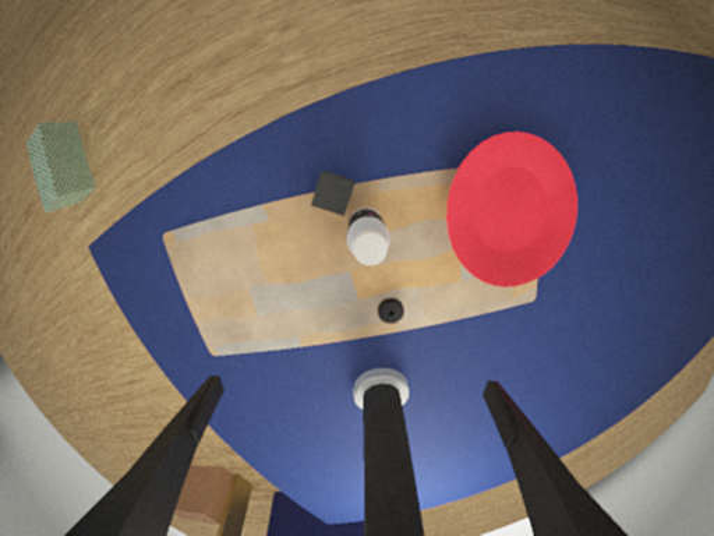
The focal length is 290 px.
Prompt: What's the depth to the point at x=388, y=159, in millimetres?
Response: 330 millimetres

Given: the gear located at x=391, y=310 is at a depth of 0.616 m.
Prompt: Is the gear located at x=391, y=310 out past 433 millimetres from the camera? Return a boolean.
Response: true

